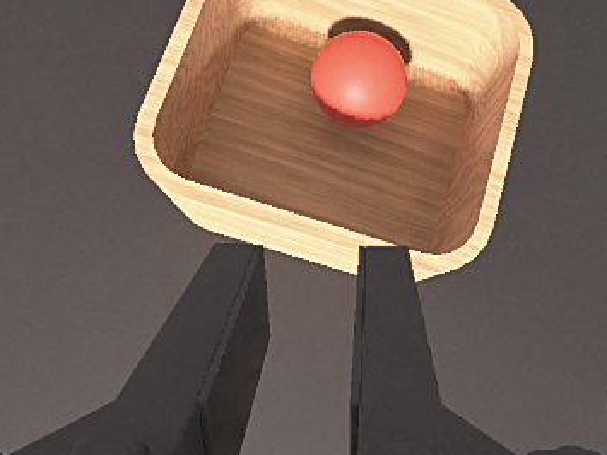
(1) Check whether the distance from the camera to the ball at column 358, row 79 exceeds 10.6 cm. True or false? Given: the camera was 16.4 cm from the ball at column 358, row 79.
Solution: True
